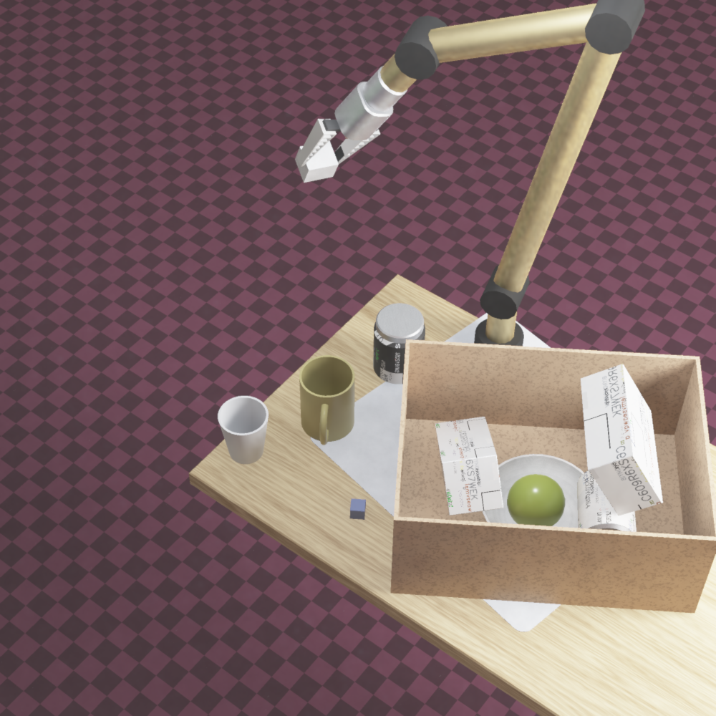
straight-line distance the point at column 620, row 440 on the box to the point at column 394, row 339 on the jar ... 1.3 feet
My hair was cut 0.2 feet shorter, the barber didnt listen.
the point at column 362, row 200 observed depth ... 11.4 feet
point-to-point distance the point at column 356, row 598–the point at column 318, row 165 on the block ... 3.5 feet
